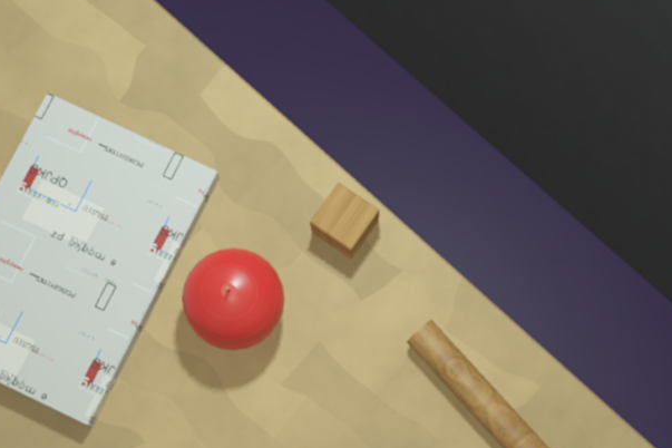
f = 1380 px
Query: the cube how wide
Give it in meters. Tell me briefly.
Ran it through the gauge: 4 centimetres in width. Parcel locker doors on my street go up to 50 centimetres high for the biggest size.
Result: Measured across, the cube comes to 0.04 meters.
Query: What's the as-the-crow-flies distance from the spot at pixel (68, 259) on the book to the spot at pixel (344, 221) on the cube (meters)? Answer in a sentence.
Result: In the real scene, the spot at pixel (68, 259) on the book and the spot at pixel (344, 221) on the cube are separated by 0.203 meters, point to point.
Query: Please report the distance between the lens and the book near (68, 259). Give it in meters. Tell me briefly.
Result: The scene depth at the book near (68, 259) is 0.997 meters.
